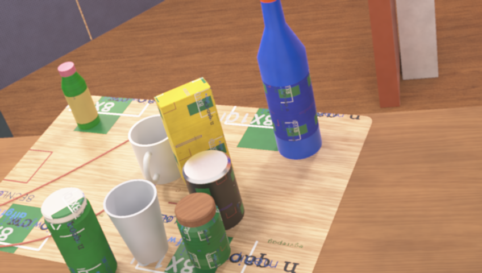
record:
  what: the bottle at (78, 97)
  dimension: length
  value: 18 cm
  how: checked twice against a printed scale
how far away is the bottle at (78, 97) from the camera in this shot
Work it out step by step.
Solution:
True span ≈ 18.0 cm (as stated)
Opposite edges: (63, 63), (91, 128)
Apparent span = √((91 − 63)² + (128 − 63)²) = 71 px
Focal length ≈ 740 px
Depth = focal length × true span ÷ apparent span = 740 × 18.0 ÷ 71 = 187.6 cm
